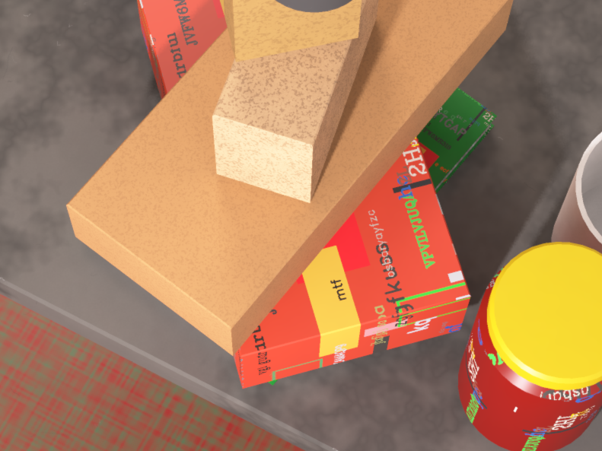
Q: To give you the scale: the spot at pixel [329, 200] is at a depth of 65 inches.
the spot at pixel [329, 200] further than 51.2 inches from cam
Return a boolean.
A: true
